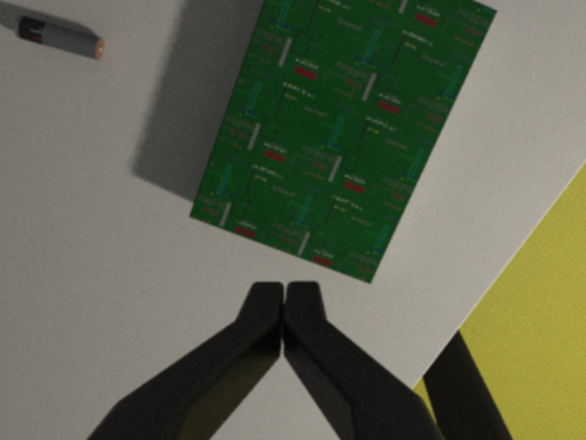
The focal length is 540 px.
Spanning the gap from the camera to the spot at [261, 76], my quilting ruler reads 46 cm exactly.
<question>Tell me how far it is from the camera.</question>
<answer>46 cm, as you mentioned.</answer>
